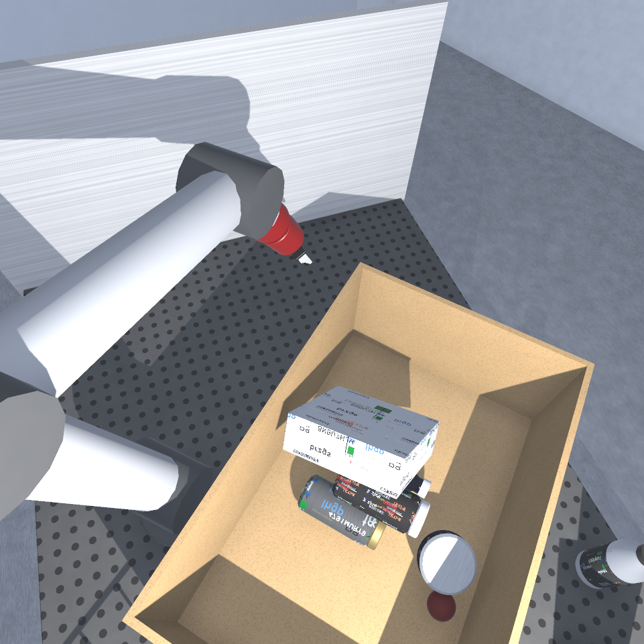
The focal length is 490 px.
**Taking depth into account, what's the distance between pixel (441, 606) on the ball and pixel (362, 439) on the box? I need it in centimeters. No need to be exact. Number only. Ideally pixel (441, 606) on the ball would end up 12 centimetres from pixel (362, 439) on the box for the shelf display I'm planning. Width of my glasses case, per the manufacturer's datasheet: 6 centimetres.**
29

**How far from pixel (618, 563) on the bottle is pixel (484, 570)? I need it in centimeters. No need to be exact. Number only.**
19

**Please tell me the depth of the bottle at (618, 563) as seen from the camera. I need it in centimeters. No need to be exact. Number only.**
68

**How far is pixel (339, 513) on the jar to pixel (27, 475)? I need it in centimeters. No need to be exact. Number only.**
52

